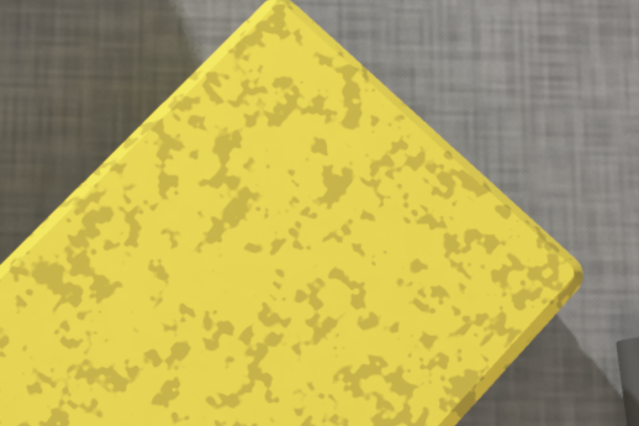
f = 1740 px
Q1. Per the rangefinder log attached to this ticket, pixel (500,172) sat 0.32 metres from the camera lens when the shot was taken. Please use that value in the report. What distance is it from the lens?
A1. 0.32 metres

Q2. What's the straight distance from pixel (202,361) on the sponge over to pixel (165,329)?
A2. about 0.008 metres

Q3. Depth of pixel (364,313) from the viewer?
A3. about 0.281 metres

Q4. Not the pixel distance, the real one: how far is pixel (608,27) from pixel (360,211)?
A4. about 0.073 metres

